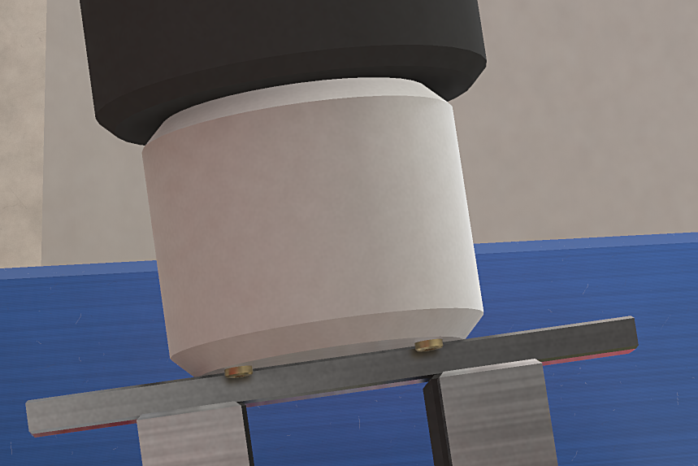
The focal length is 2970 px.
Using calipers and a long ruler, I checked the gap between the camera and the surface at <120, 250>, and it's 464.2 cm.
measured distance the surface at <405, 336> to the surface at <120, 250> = 407.8 cm
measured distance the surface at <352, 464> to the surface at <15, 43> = 254 cm
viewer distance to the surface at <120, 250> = 464.2 cm
